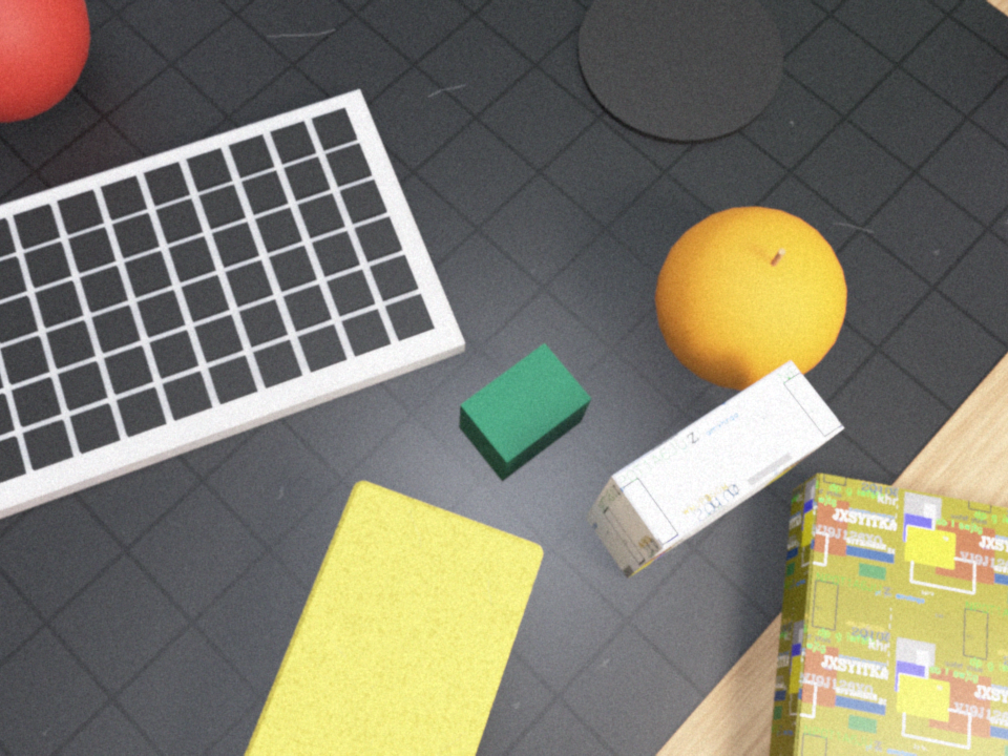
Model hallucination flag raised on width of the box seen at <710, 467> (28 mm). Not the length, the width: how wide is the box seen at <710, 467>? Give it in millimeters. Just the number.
30
